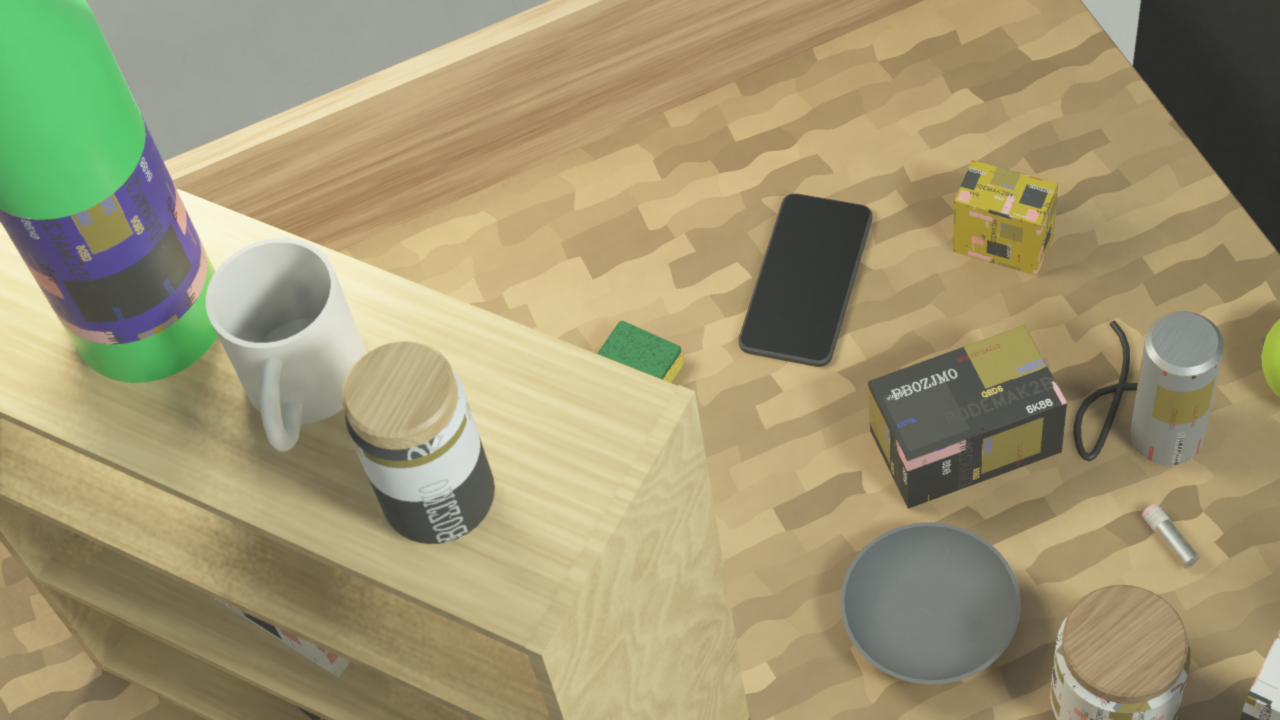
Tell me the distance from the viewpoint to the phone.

around 173 cm

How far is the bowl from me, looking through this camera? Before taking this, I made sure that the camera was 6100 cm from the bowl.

That 6100 cm doesn't fit this picture. I'd estimate 158 cm.

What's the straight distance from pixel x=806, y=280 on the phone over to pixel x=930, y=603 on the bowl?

around 29 cm

